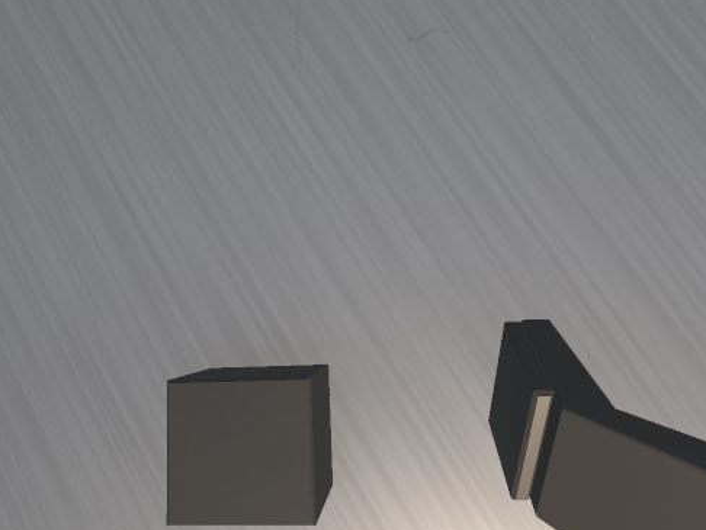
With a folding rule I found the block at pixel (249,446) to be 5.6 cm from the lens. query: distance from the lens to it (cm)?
The answer is 5.6 cm.
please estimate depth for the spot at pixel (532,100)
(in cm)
Depth: 7 cm.
